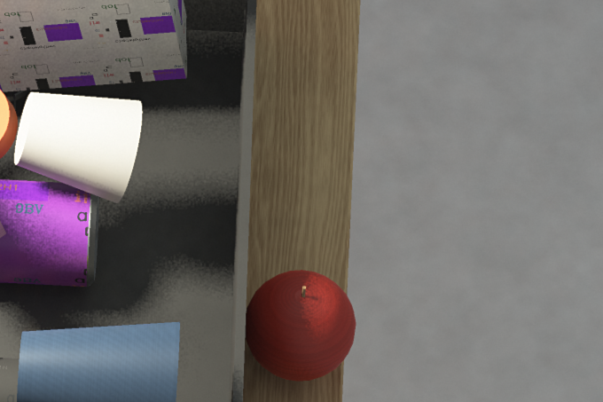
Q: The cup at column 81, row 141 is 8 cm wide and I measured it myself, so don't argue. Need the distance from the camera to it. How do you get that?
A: True size ≈ 8.0 cm (given)
Opposite edges: (20, 127), (136, 153)
Size in the image = sqrt((136 - 20)^2 + (153 - 127)^2) = 119 px
Focal length ≈ 2910 px
Depth = focal length * true size / size in the image = 2910 * 8.0 / 119 = 195.6 cm
